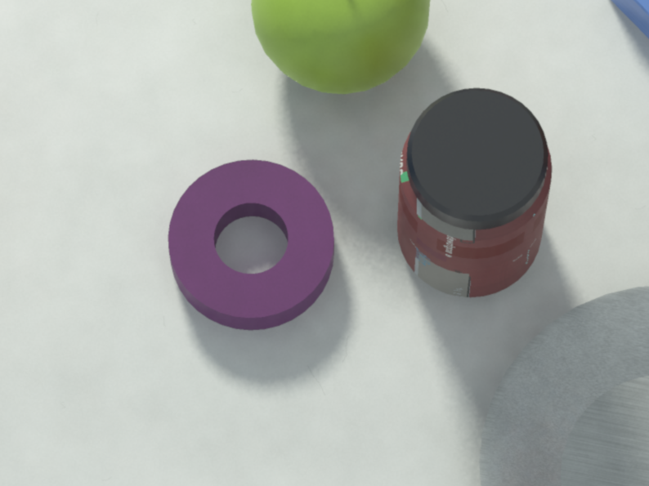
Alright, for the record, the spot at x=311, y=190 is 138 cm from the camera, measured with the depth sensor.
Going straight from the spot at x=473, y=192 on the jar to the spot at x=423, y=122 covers 3 cm.
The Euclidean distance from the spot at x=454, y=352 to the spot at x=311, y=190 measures 8 cm.
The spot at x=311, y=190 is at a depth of 138 cm.
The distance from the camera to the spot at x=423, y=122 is 131 cm.
